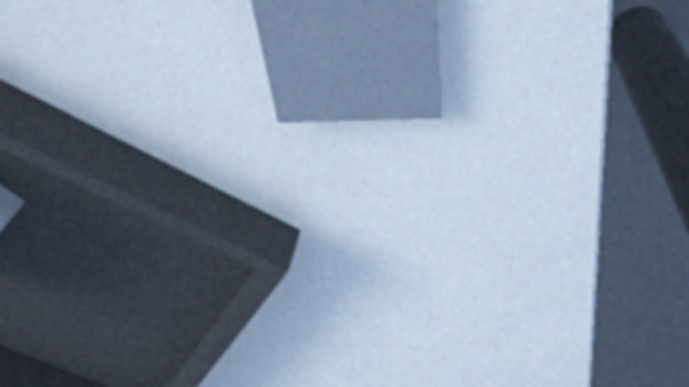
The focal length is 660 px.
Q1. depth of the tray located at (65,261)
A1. 347 mm

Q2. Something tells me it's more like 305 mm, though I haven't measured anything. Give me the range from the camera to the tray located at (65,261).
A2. 347 mm

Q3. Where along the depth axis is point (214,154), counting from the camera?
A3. 297 mm

